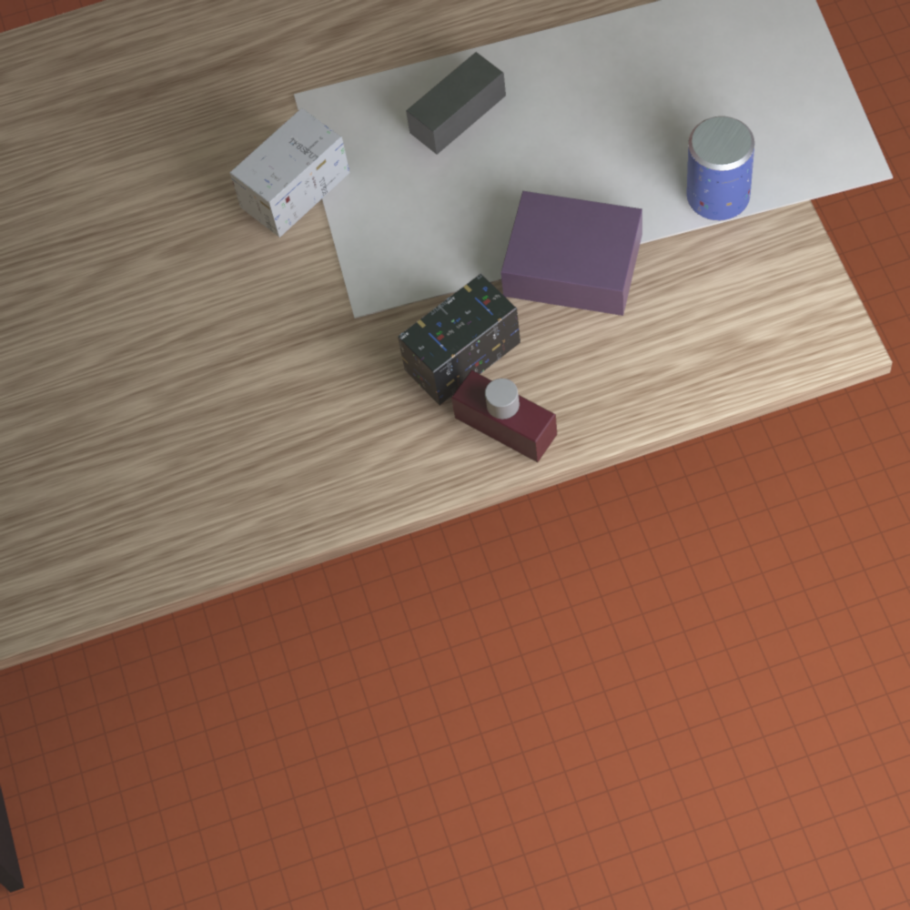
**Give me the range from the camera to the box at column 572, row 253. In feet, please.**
8 feet

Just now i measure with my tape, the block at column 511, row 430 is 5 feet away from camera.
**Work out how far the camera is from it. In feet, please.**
5 feet

